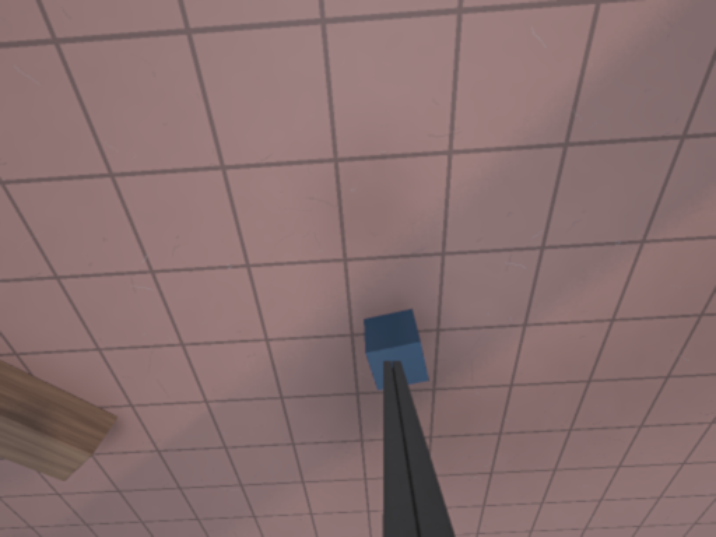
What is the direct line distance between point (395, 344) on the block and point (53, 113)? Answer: ~18.5 centimetres.
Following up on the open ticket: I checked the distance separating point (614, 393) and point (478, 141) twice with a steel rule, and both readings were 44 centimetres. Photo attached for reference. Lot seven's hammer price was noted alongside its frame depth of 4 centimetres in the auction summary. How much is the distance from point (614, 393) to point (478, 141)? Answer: 44 centimetres.
